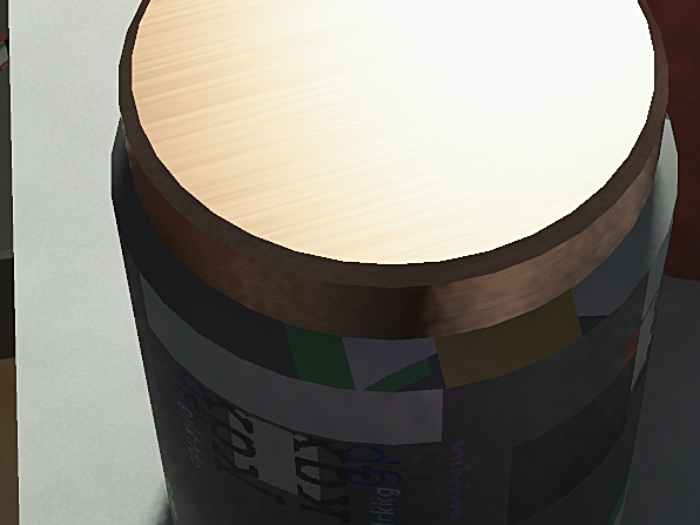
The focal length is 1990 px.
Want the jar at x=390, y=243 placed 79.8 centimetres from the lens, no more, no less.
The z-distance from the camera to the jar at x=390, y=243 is 23.9 centimetres.
